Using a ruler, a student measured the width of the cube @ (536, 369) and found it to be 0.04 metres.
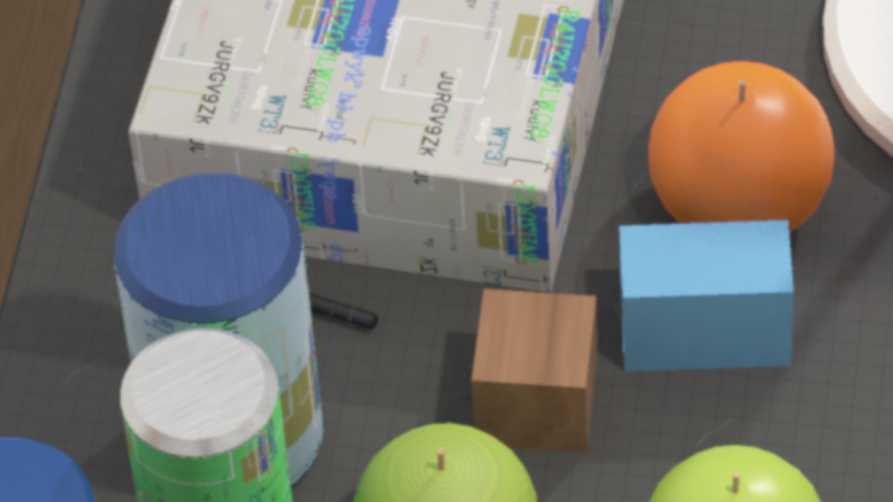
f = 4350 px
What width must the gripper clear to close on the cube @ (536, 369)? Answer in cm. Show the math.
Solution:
True size ≈ 4.0 cm (as stated)
No estimate is needed, so the answer is 4.0 cm.
